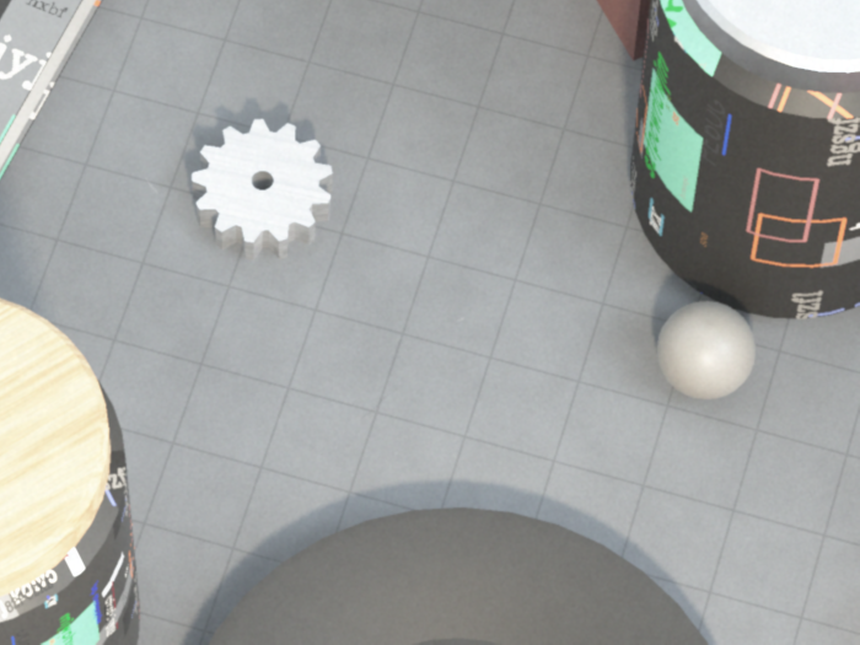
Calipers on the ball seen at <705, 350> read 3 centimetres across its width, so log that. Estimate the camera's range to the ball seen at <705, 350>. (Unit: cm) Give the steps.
True size ≈ 3.0 cm (your figure)
Endpoints: (657, 350), (754, 350)
Size in the image = 754 - 657 = 97 px
Focal length ≈ 4400 px
Distance from the camera = focal length × true size / size in the image = 4400 × 3.0 / 97 = 136.1 cm
